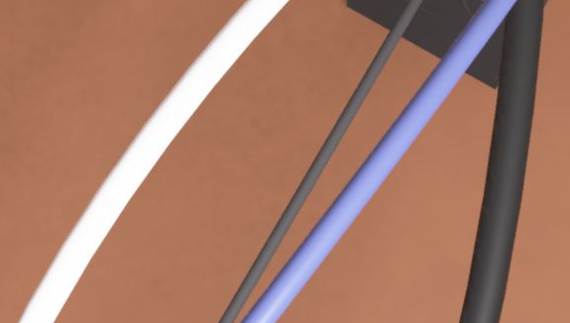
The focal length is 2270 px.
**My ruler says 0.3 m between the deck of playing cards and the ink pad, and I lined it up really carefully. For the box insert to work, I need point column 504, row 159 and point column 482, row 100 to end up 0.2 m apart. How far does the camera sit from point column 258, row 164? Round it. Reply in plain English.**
I'd say 0.85 m.

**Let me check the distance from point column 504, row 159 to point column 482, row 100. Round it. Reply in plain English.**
Looks like 0.22 m.

